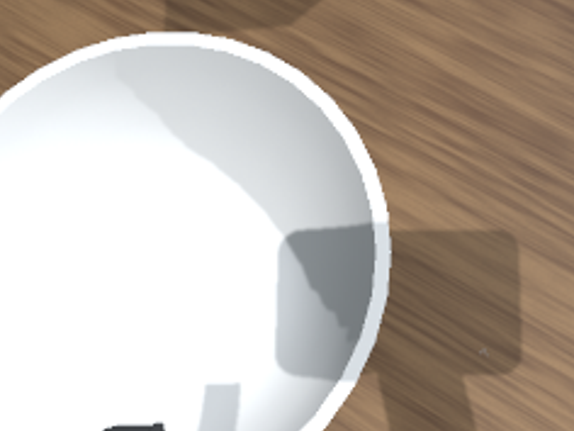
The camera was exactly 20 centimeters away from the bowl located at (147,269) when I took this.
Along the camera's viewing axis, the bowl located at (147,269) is 20 centimeters out.
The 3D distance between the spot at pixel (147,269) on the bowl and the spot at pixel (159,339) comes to 1.8 centimeters.
